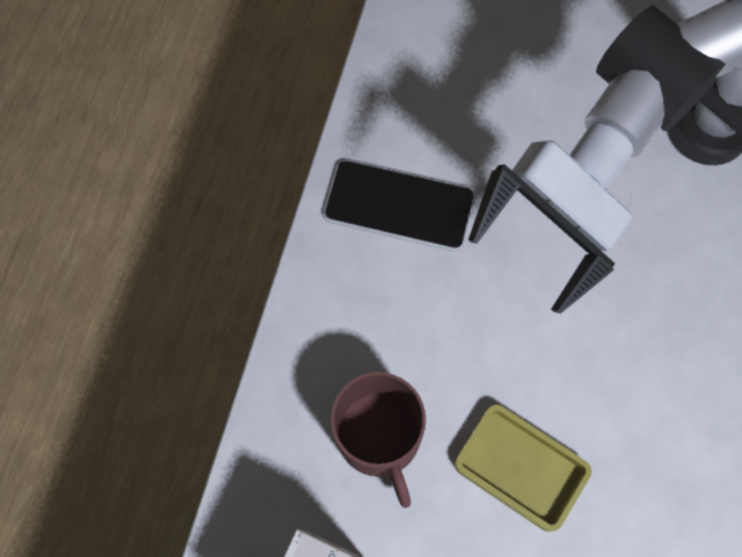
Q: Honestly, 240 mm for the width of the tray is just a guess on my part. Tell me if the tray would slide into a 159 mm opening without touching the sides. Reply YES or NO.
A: YES
